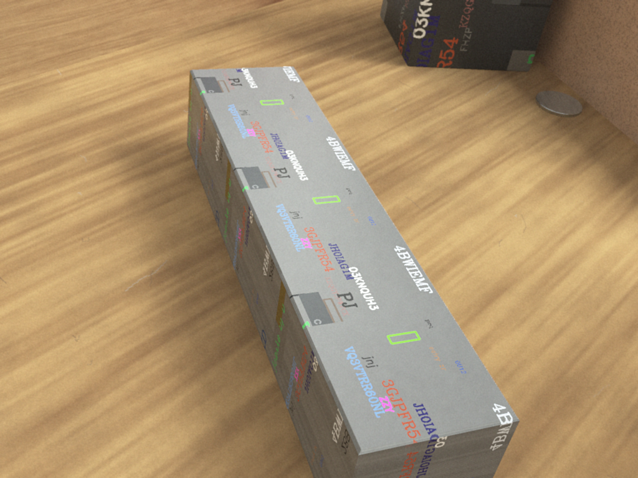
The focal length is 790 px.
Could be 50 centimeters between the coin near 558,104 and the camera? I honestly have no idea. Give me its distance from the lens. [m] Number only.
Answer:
0.431
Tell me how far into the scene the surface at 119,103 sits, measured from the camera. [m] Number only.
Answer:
0.373
